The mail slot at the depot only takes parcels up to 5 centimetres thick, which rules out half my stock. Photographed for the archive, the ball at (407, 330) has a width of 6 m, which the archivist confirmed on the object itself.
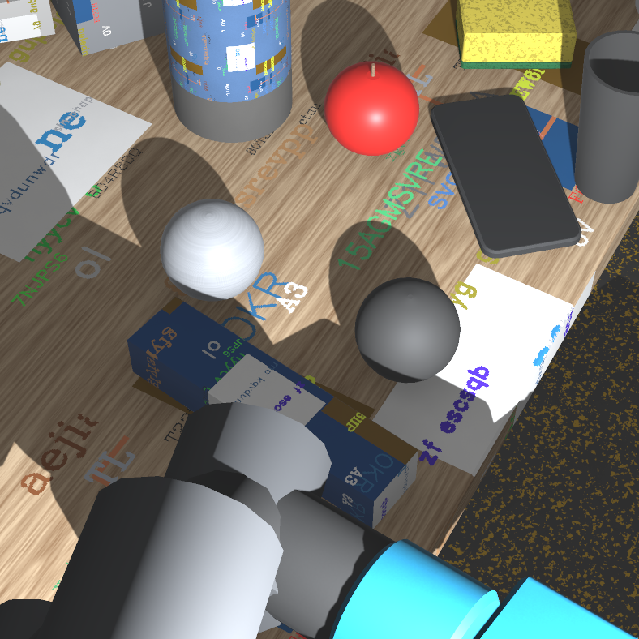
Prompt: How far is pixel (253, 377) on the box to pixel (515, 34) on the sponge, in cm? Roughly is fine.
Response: 37 centimetres.

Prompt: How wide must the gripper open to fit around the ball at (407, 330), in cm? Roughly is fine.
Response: Roughly 6 centimetres. The 6 m figure must have the wrong number or unit.

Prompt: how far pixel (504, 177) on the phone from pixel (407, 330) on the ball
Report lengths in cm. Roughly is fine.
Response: 20 centimetres.

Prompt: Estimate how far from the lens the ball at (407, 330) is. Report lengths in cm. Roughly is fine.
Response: 84 centimetres.

